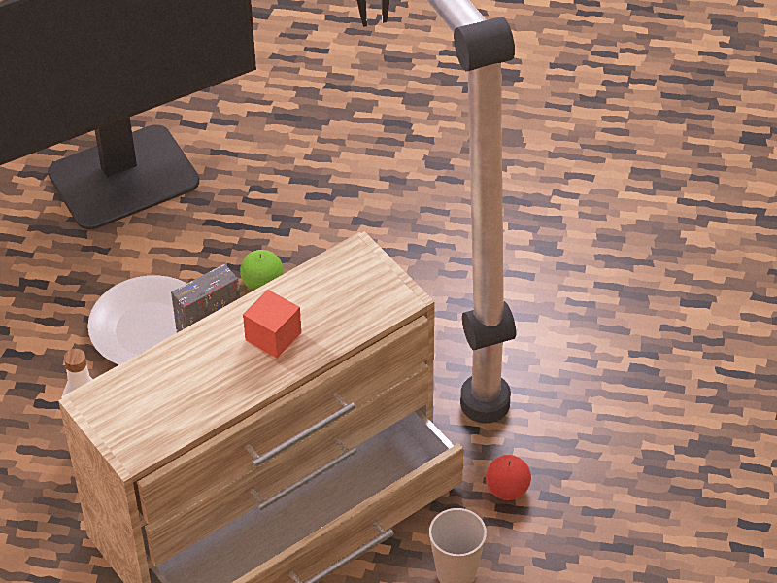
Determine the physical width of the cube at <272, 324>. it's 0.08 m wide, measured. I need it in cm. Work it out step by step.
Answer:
True span = 8.0 cm (given)
No estimate is needed, so the answer is 8.0 cm.
